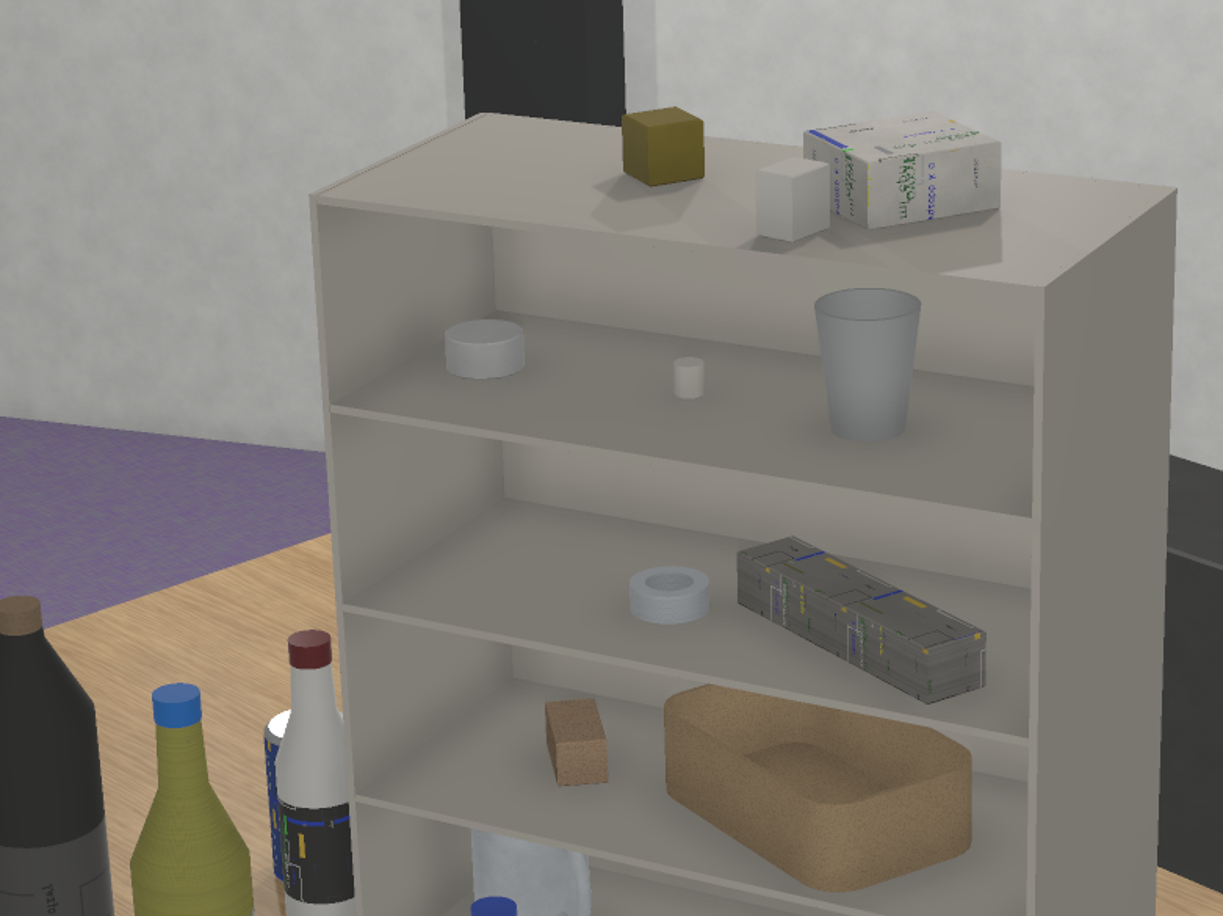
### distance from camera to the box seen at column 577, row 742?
230 centimetres.

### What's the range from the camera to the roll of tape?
220 centimetres.

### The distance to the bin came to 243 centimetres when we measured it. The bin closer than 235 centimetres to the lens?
No.

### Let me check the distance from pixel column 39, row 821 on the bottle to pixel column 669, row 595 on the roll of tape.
46 centimetres.

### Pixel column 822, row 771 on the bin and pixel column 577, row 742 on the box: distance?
18 centimetres.

